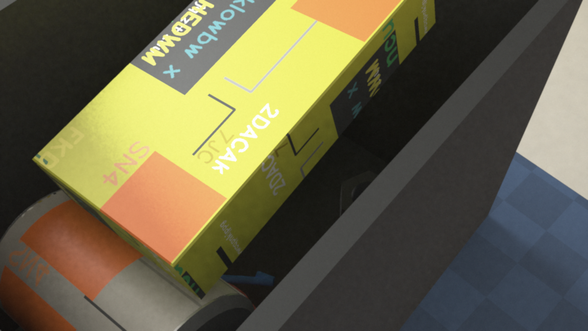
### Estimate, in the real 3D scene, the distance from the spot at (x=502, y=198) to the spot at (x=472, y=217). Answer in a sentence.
The vector from the spot at (x=502, y=198) to the spot at (x=472, y=217) has a length of 0.079 m.

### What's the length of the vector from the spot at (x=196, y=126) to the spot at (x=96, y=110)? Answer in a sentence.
Measured point to point, the spot at (x=196, y=126) and the spot at (x=96, y=110) are 0.05 m apart.

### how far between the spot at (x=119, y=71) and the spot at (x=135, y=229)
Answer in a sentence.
The vector from the spot at (x=119, y=71) to the spot at (x=135, y=229) has a length of 0.15 m.

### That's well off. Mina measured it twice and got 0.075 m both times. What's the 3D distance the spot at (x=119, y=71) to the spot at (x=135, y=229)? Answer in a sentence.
In the real scene, the spot at (x=119, y=71) and the spot at (x=135, y=229) are separated by 0.075 m, point to point.

